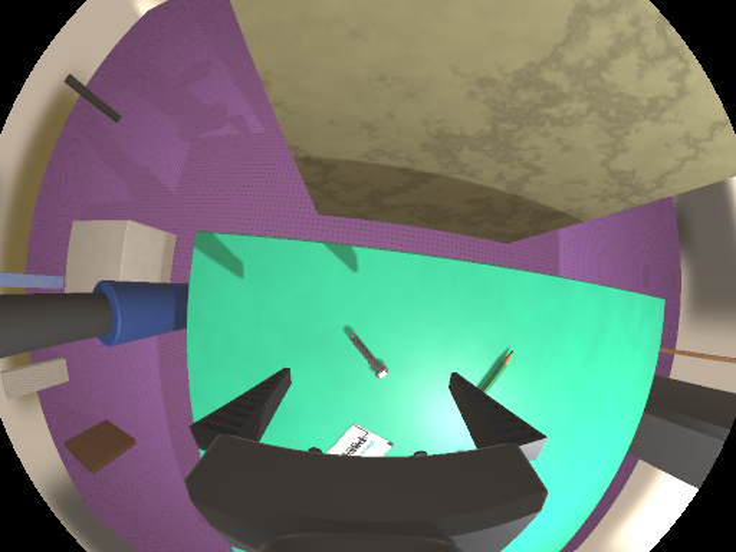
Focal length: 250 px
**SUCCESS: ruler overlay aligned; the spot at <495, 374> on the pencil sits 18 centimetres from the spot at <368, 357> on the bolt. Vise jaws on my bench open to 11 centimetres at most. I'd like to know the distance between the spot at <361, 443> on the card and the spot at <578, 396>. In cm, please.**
41.8 centimetres

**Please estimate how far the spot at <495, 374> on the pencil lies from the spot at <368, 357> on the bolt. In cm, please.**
18 centimetres

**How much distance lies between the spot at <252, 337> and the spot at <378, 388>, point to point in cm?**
17.2 centimetres

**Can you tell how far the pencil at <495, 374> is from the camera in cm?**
28.8 centimetres

